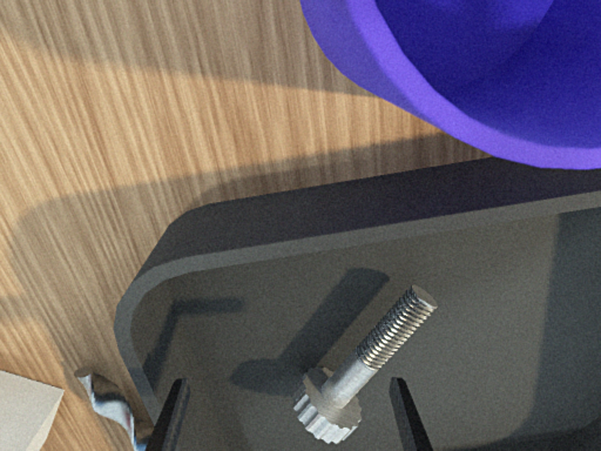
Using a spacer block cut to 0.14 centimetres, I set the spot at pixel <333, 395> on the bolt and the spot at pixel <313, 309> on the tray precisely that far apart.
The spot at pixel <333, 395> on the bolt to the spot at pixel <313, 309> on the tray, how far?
It looks closer to 3.4 centimetres, so I'd double-check that 0.14 centimetres.
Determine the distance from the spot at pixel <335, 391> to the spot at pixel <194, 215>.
Approximately 8.7 centimetres
